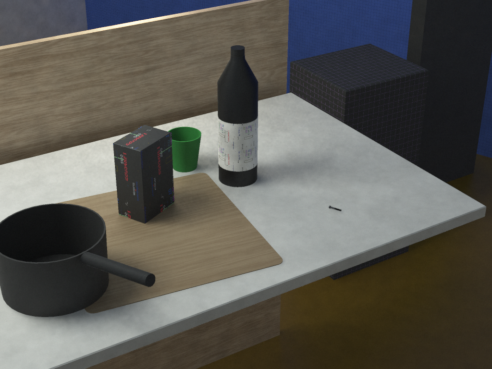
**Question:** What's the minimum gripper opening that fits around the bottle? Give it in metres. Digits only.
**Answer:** 0.09

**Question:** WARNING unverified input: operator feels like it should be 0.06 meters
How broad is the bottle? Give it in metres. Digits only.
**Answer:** 0.09

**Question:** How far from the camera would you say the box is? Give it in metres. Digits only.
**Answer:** 1.7

